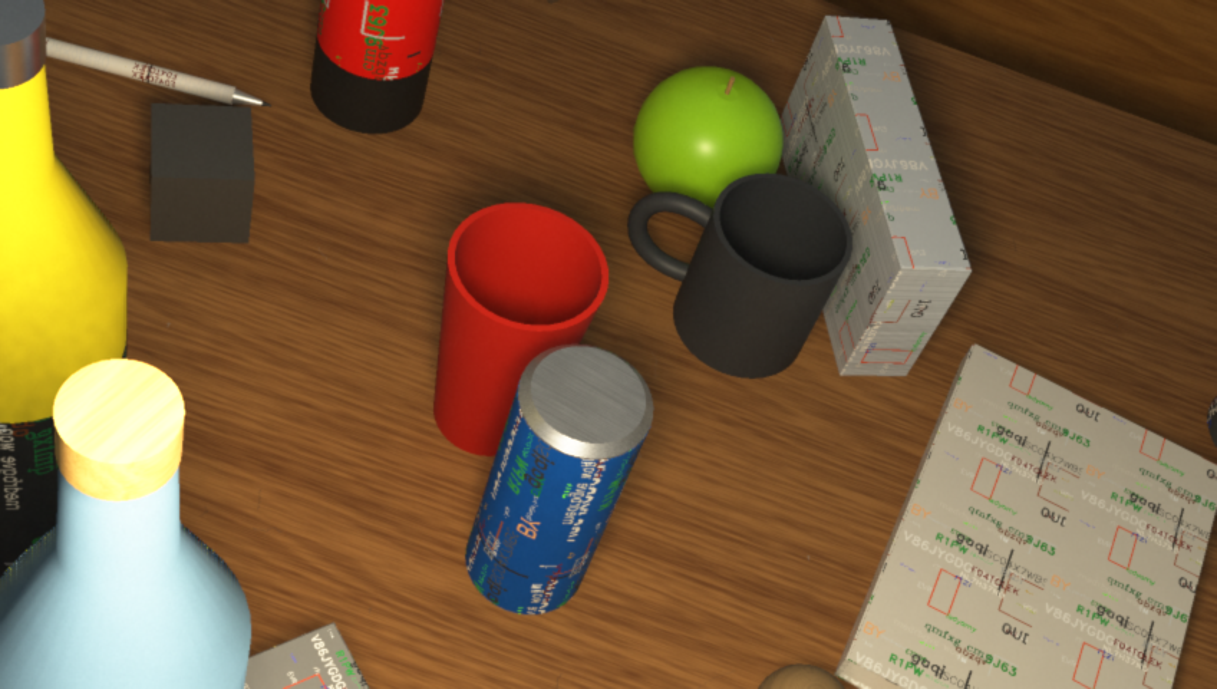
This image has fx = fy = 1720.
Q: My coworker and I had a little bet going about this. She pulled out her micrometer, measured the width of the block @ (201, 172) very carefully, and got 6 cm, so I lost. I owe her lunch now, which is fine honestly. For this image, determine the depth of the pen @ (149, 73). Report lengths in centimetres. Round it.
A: 113
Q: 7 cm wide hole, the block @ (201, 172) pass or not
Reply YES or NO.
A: YES
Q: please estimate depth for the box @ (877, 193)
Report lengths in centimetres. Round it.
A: 107
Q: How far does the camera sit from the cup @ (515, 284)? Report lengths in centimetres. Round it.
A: 100
